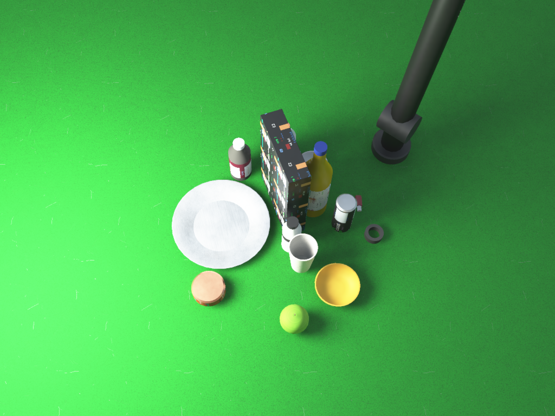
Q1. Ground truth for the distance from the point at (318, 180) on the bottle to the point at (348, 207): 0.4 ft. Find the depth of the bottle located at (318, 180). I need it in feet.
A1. 5.5

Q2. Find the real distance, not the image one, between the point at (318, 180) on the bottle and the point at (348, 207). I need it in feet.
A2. 0.4

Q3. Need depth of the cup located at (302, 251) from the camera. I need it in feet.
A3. 5.9

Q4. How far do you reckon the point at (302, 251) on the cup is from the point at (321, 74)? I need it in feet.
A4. 2.2

